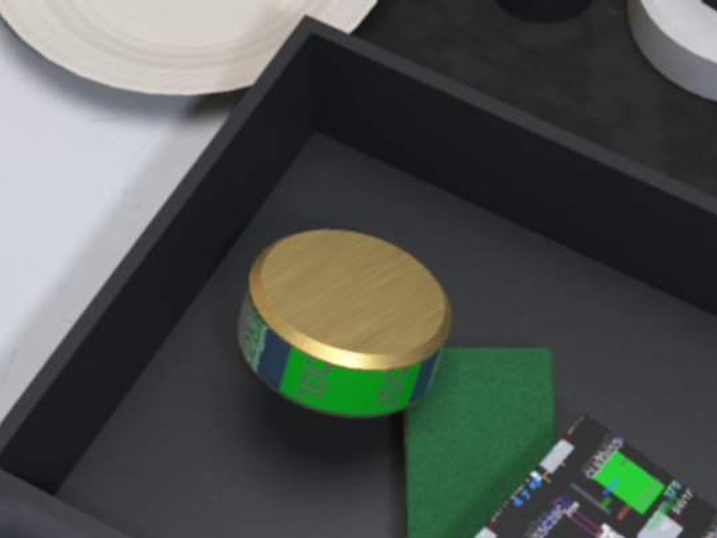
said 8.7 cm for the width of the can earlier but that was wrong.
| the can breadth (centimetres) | 8.2 |
